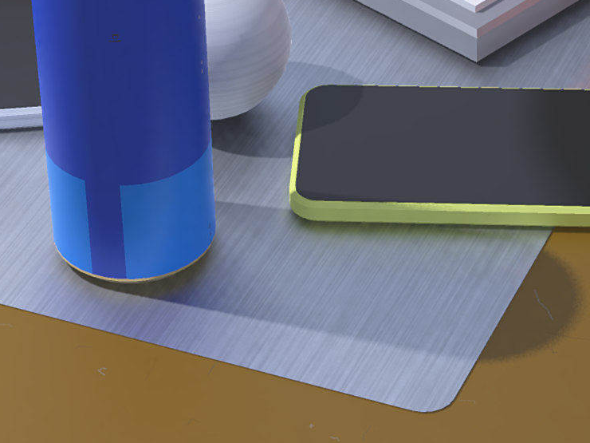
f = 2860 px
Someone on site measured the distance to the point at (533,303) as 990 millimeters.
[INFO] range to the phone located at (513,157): 1043 millimeters
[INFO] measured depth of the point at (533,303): 990 millimeters
